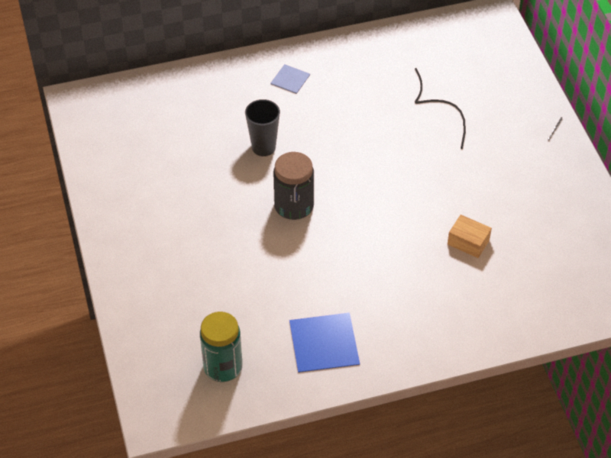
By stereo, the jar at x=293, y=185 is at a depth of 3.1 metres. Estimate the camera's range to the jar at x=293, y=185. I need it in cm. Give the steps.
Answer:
Distance from the camera = 310.0 cm (from the question)
There's nothing to calculate: the depth is 310.0 cm.
